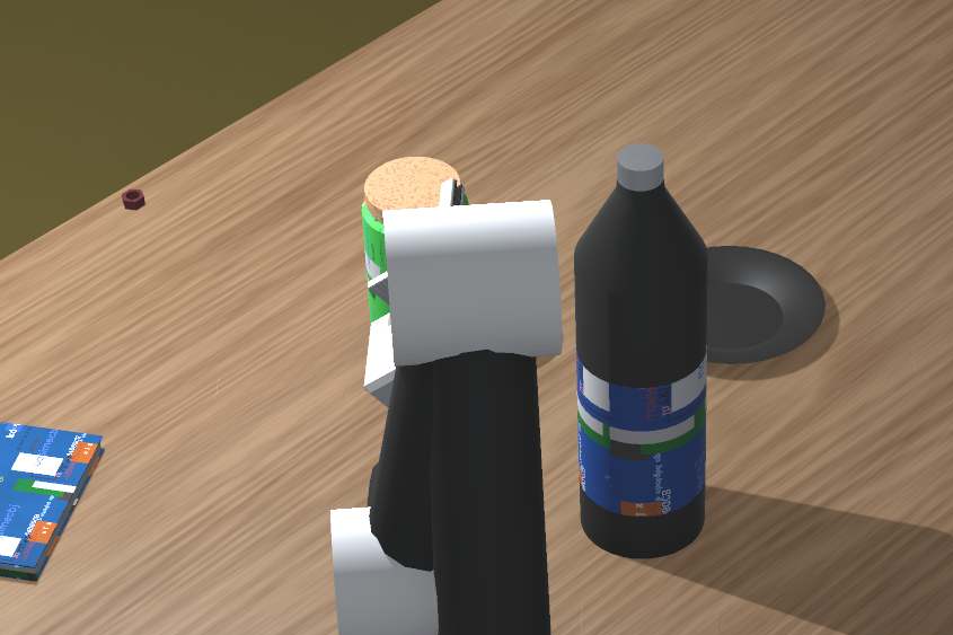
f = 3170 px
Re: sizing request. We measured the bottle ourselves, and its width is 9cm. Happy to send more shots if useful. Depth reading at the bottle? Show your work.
Physical size = 9.0 cm (your figure)
Edges: (576, 351), (706, 351)
Size in the image = 706 − 576 = 130 px
Depth = focal length × physical size / size in the image = 3170 × 9.0 / 130 = 219.5 cm
